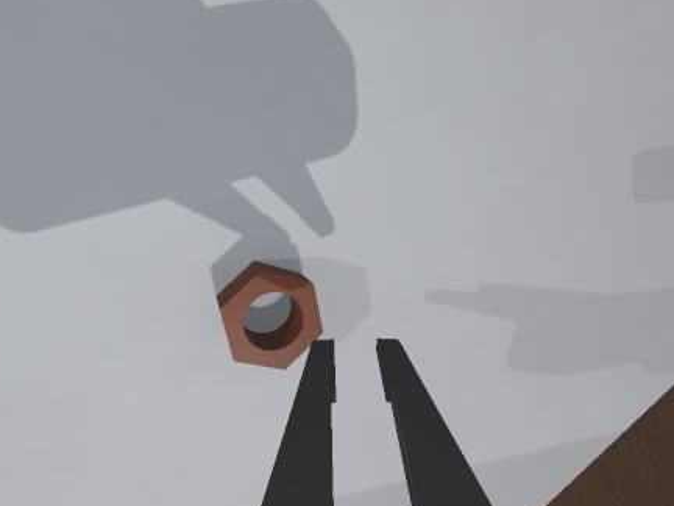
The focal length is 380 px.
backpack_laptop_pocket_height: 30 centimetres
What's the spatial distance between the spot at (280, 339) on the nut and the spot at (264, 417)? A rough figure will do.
Just about 5 centimetres.
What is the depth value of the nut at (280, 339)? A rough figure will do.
It's about 16 centimetres away.
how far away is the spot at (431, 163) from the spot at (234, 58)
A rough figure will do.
Estimated: 10 centimetres.
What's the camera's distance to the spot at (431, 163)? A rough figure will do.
Its depth is about 19 centimetres.
